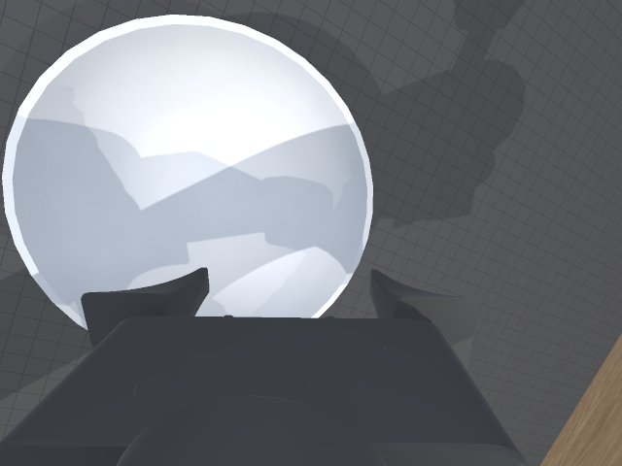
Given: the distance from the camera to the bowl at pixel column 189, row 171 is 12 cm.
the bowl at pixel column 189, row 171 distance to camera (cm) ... 12
